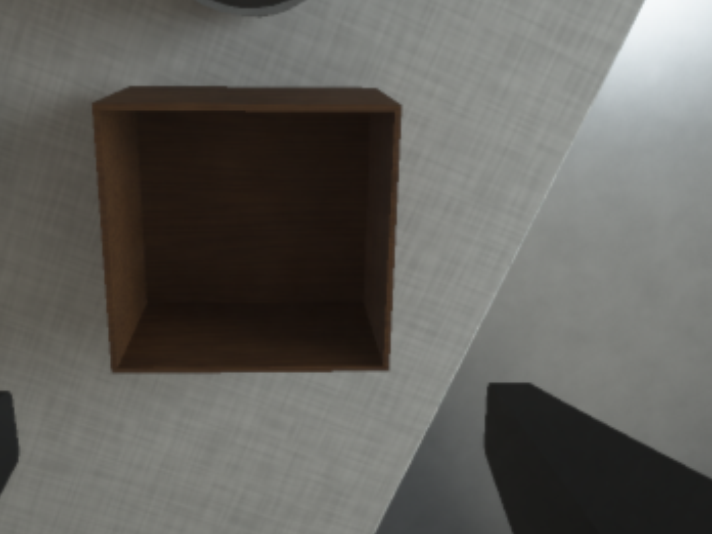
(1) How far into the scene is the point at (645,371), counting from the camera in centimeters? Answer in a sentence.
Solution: The z-distance from the camera to the point at (645,371) is 120cm.
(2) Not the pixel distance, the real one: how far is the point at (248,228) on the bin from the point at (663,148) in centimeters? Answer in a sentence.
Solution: As the crow flies, the point at (248,228) on the bin to the point at (663,148) is 86.1cm.
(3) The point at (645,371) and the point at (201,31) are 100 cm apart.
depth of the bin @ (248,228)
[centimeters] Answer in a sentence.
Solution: Measured from the camera, the bin @ (248,228) is 38.9cm away.
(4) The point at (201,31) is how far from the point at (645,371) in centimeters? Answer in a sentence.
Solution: The Euclidean distance from the point at (645,371) to the point at (201,31) measures 100cm.
